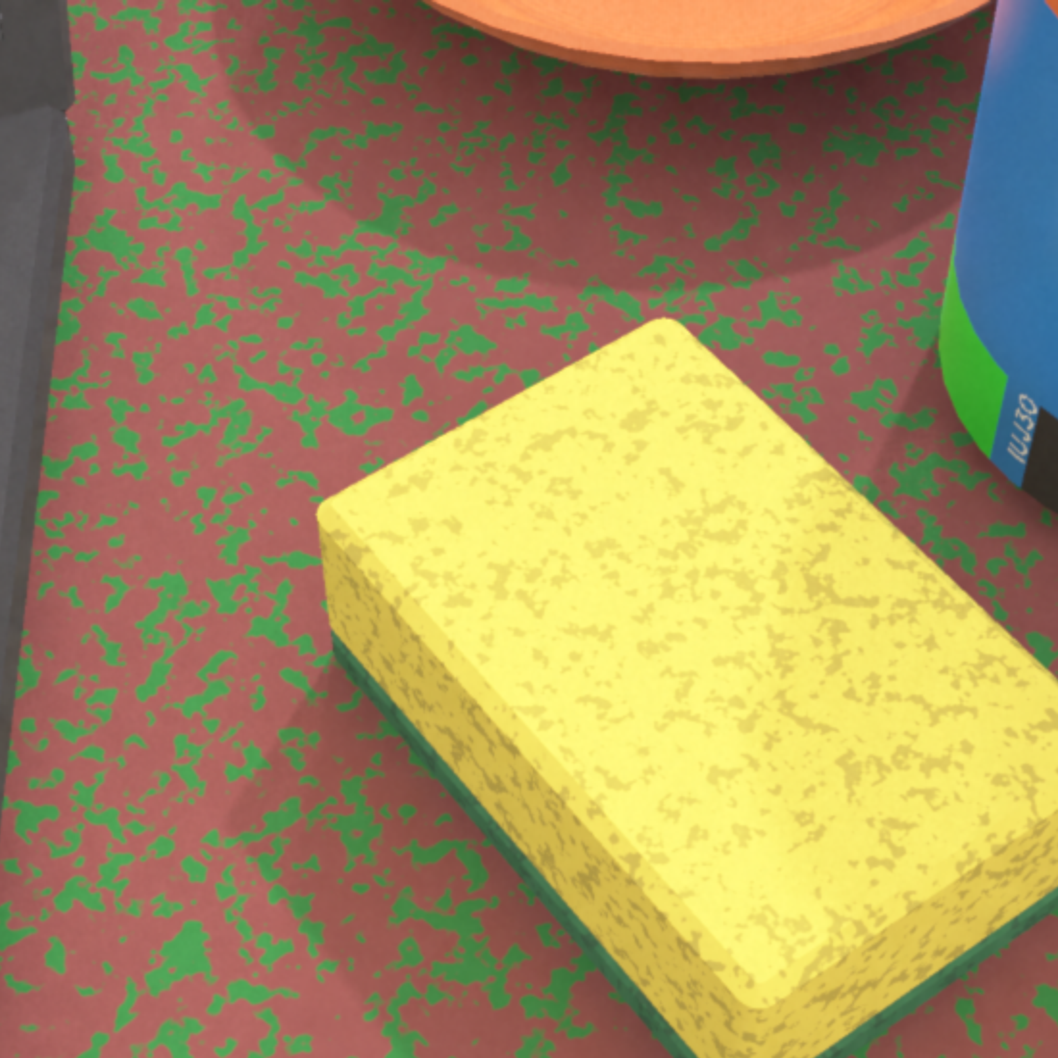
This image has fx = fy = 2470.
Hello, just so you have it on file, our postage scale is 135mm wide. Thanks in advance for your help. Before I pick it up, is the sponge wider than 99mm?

no

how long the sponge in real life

92mm

